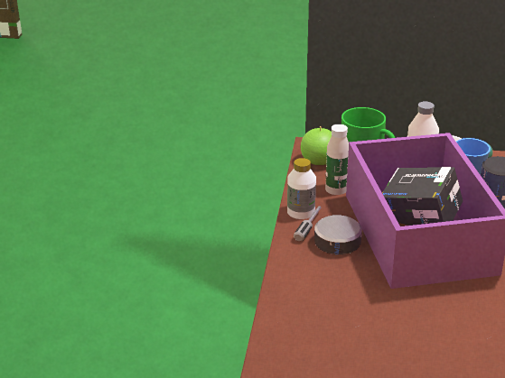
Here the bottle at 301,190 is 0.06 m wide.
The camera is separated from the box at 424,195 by 1.92 m.
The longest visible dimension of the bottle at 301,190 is 0.13 m.
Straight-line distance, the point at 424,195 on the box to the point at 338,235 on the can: 0.2 m.
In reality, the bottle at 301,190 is 0.06 m wide.
